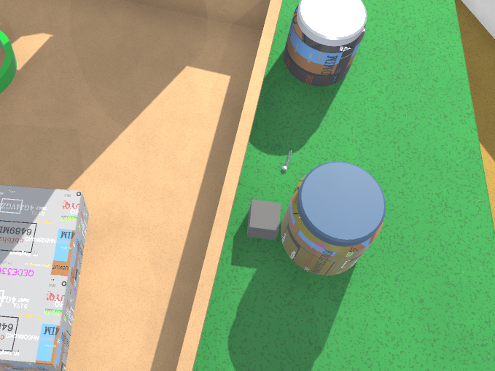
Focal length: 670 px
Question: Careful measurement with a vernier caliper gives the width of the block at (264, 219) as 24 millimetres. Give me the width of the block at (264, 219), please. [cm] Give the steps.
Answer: Actual size = 2.4 cm, as given
No estimate is needed, so the answer is 2.4 cm.
